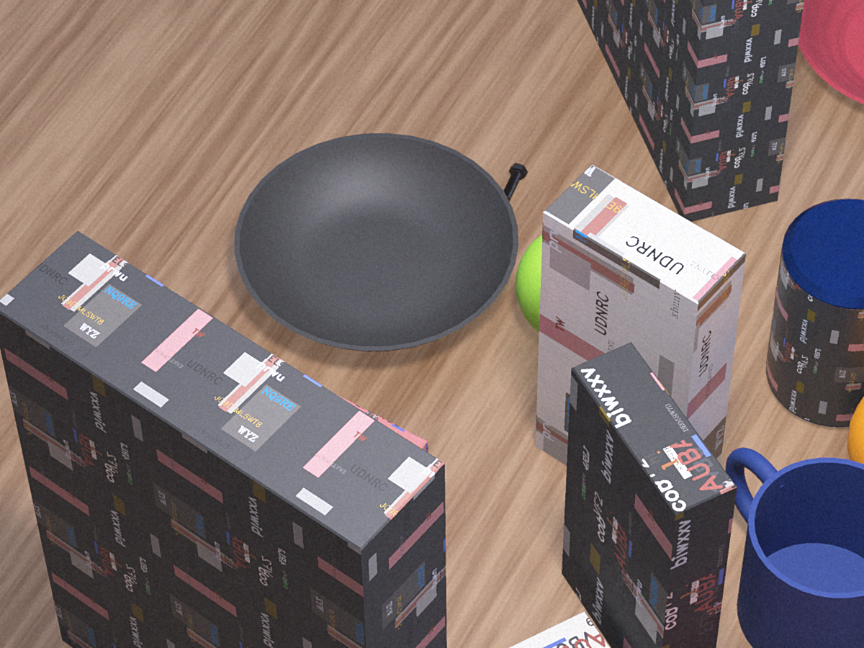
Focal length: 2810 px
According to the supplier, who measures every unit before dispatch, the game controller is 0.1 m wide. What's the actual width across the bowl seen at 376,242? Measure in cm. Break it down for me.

Distance from the camera ~ 155.9 cm
Edge pixels: (235, 242), (518, 242)
Span in pixels = 518 - 235 = 283 px
Actual span = distance from the camera * span in pixels / focal length = 155.9 * 283 / 2810 = 15.7 cm
